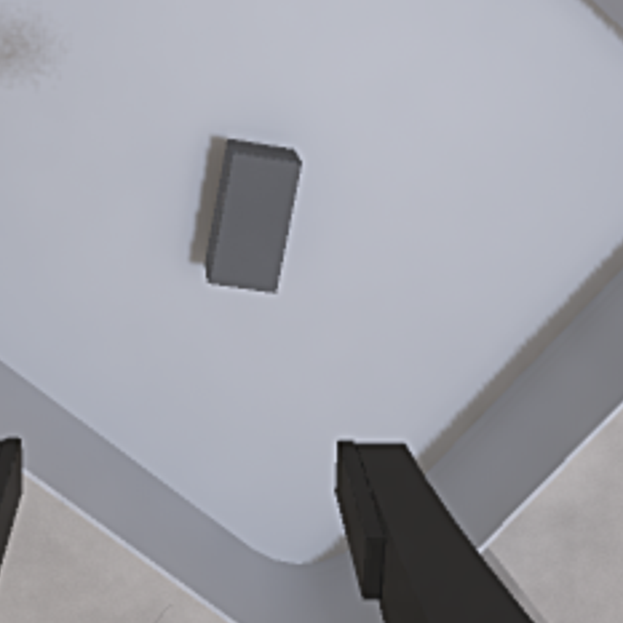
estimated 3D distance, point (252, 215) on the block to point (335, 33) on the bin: 0.085 meters
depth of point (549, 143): 0.448 meters
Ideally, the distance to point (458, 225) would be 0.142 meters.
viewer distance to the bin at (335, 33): 0.416 meters
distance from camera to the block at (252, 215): 0.411 meters
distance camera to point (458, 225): 0.455 meters
